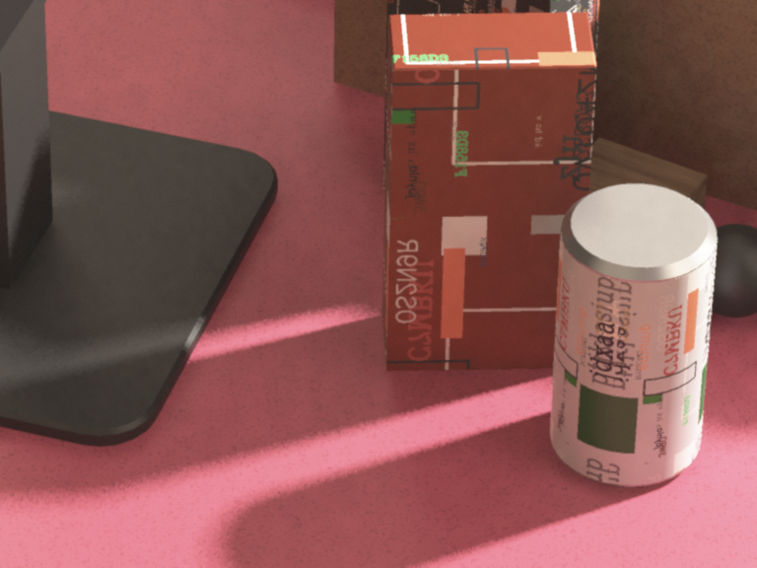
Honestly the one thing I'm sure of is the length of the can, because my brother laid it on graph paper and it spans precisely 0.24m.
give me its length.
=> 0.24m.
